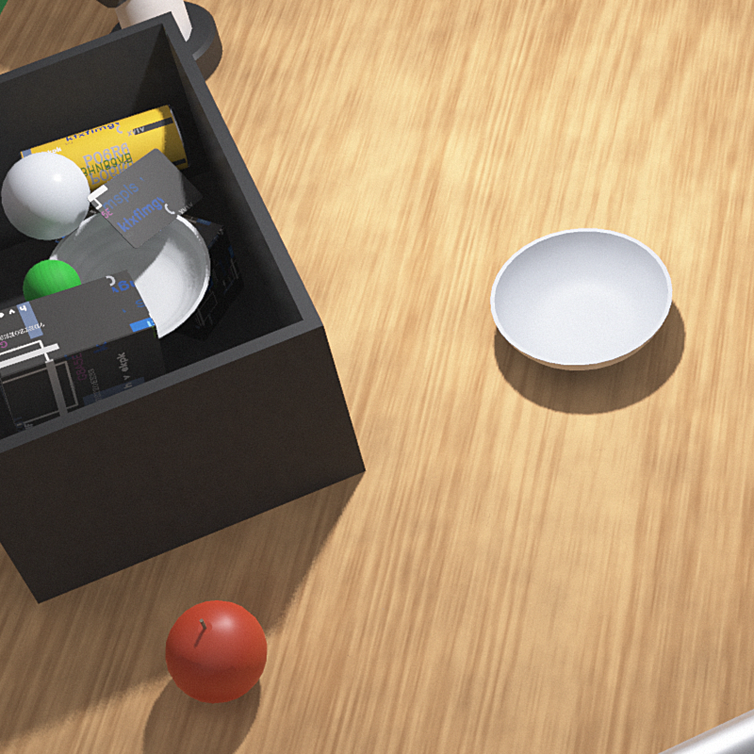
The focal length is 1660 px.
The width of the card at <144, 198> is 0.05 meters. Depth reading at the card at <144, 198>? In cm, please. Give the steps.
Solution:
Real size ~ 5.0 cm (from the question)
Edges: (124, 170), (166, 225)
Size in the image = sqrt((166 - 124)**2 + (225 - 170)**2) = 69 px
Depth = focal length * real size / size in the image = 1660 * 5.0 / 69 = 120.3 cm
